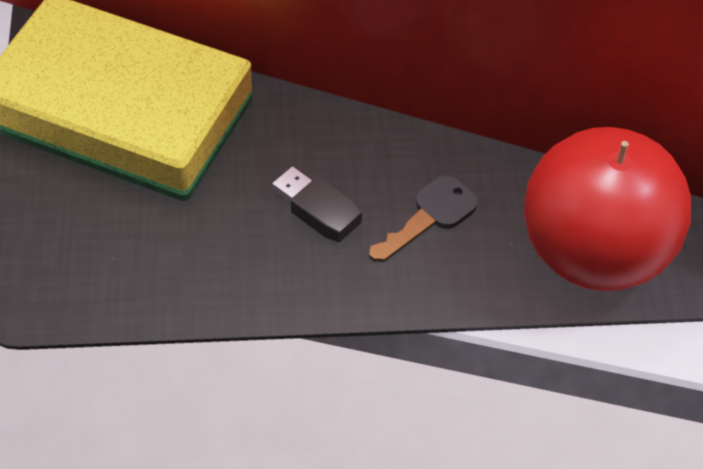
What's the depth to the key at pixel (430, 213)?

Approximately 22.7 inches.

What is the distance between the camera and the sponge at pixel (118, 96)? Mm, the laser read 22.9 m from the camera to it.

That 22.9 m doesn't fit this picture. I'd estimate 22.9 inches.

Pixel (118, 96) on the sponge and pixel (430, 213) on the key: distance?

Approximately 5.3 inches.

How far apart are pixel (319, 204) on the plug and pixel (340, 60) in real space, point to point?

Approximately 2.7 inches.

